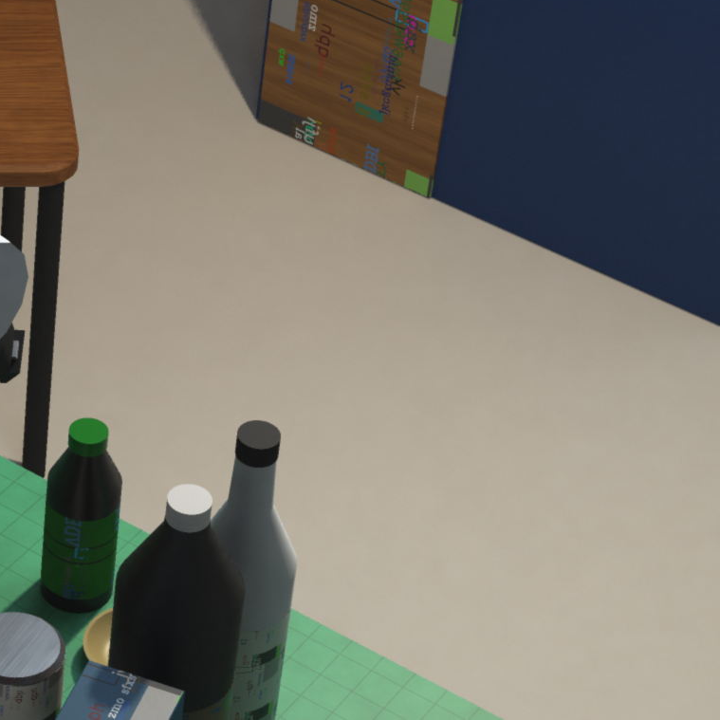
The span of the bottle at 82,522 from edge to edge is 0.06 meters.
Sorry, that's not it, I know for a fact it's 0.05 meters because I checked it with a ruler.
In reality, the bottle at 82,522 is 0.05 meters wide.
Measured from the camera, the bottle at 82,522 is 2.03 meters away.
